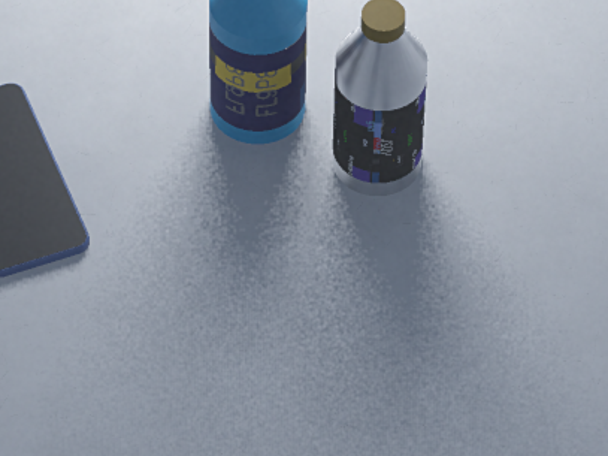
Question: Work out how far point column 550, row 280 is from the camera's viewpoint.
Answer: Roughly 2.59 m.

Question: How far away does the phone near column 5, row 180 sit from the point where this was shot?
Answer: Roughly 2.62 m.

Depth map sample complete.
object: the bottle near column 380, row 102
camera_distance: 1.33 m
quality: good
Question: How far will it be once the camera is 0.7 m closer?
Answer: 0.63 m.

